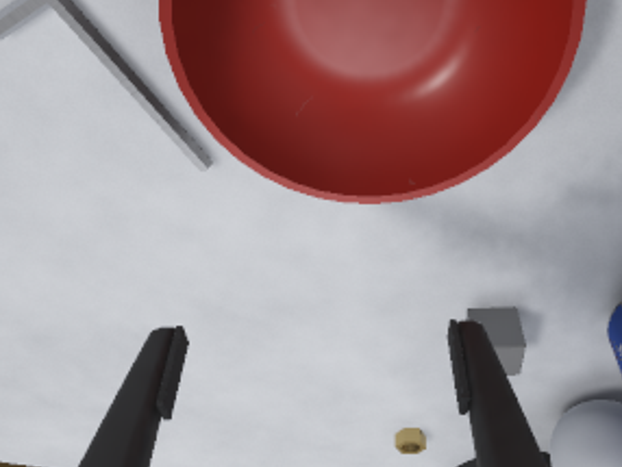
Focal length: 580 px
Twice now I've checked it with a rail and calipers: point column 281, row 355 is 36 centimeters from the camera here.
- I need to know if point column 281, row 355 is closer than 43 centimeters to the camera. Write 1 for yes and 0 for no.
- 1
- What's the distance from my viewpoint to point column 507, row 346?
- It's 30 centimeters away.
